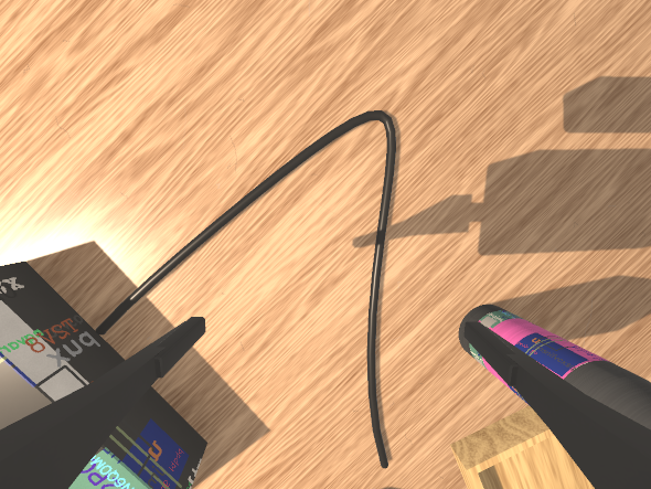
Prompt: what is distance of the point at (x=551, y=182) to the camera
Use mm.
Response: 226

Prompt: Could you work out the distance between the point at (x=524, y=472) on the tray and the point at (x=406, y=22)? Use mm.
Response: 394

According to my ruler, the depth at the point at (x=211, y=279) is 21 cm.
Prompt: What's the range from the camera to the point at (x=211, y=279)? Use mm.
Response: 210

